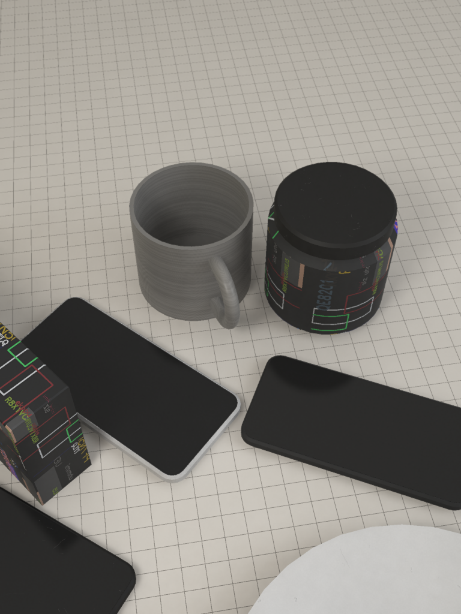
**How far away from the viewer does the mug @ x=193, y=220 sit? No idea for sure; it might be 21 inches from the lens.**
23.9 inches

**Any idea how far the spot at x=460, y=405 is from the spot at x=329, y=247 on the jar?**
5.6 inches

